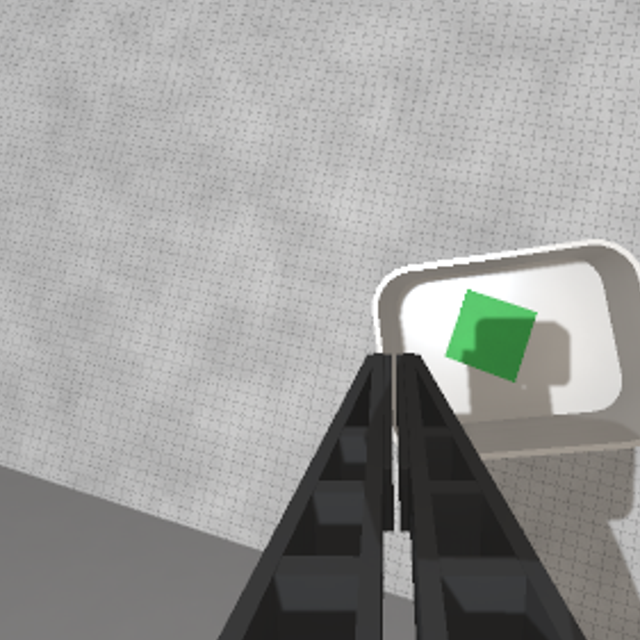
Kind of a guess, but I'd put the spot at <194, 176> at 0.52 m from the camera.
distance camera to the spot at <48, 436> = 0.51 m
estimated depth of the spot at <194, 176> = 0.459 m
